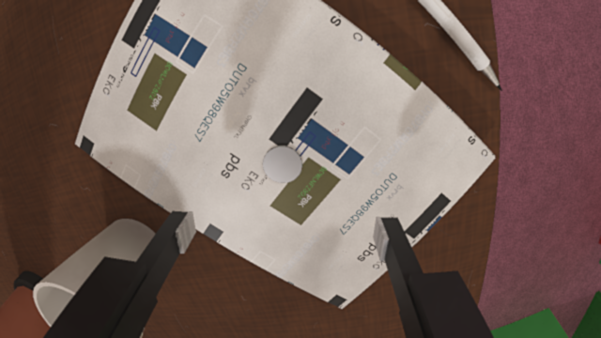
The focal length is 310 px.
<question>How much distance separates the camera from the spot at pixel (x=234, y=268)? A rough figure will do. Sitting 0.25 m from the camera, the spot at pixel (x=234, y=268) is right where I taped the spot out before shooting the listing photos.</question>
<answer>0.25 m</answer>
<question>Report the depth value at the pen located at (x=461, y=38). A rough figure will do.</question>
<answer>around 0.16 m</answer>
